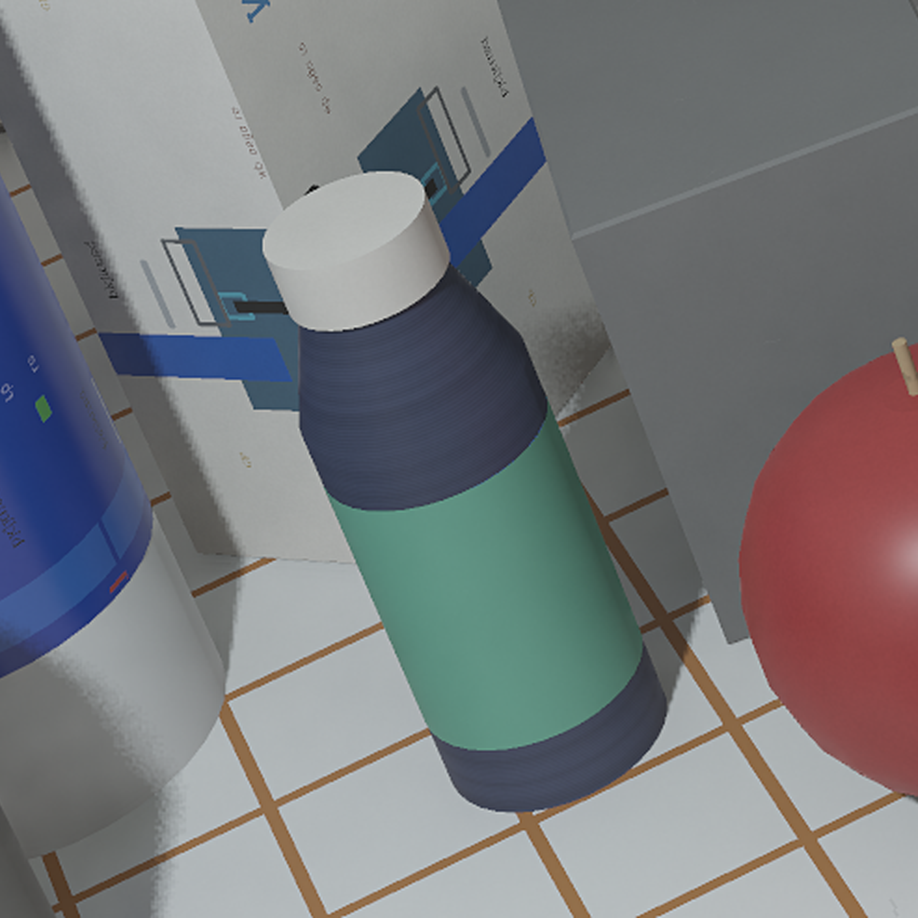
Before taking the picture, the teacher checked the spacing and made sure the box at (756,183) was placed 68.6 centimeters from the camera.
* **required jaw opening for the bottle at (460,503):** 3.5 centimeters
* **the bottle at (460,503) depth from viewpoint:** 67.3 centimeters
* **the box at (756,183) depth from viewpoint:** 68.6 centimeters
